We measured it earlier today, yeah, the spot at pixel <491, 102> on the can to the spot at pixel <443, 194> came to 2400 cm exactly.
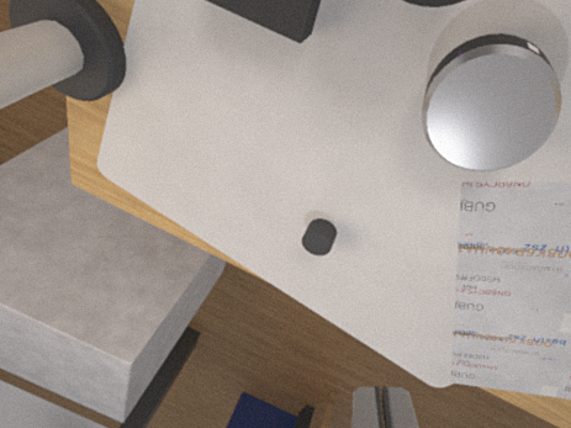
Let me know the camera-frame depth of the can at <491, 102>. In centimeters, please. 24.3 cm
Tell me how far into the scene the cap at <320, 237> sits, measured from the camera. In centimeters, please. 37.8 cm
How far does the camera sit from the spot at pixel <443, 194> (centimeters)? 33 cm
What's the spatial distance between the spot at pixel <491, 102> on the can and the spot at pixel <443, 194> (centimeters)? 2400 cm can't be right. It looks like about 10.2 cm.
